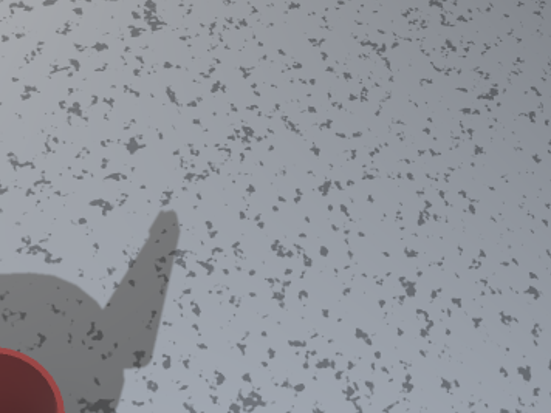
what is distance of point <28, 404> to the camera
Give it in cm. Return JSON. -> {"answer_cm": 38.9}
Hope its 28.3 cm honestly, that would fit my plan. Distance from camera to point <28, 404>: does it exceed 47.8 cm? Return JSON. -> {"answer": false}
